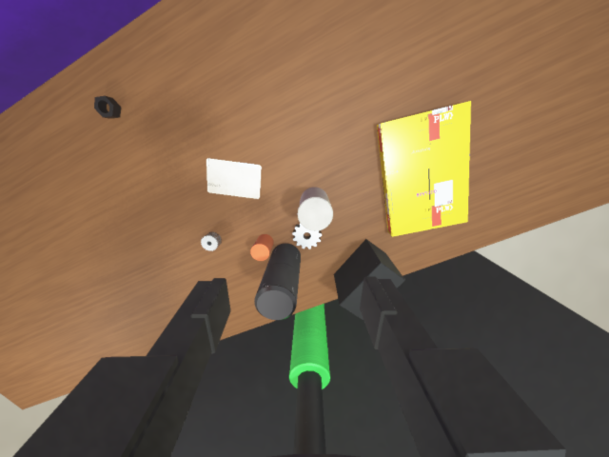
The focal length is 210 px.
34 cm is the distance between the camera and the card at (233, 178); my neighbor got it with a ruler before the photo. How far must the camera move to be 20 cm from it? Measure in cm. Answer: 14 cm
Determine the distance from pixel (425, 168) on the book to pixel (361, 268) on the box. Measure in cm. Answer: 17.3 cm
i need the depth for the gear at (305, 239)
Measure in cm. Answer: 35.8 cm
